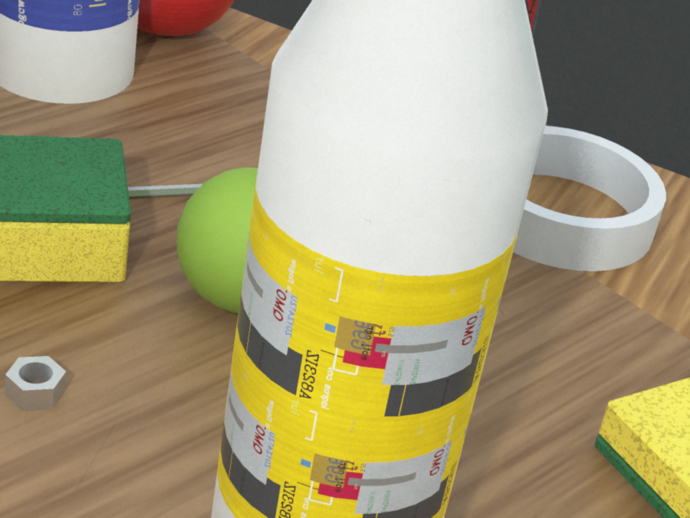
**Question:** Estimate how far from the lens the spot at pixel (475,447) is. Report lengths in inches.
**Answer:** 22.2 inches.

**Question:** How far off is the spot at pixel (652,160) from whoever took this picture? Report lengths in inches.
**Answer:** 82.3 inches.

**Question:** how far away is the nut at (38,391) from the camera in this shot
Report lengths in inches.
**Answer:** 21.2 inches.

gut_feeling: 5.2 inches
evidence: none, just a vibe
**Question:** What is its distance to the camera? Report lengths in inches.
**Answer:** 21.2 inches.

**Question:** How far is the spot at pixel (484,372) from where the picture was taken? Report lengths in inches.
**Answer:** 23.8 inches.

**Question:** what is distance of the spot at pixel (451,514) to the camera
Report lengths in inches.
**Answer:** 20.9 inches.

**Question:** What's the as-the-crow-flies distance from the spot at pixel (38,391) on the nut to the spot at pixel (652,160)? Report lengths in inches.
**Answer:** 65.3 inches.

